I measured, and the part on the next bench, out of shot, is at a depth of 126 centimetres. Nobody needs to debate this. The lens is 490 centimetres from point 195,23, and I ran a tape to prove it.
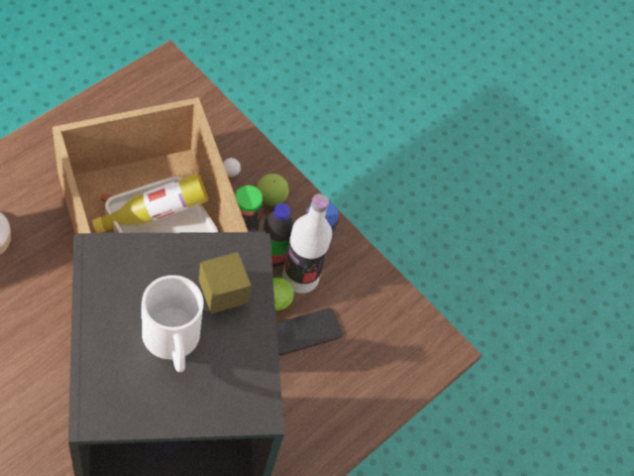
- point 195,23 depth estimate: 490 centimetres
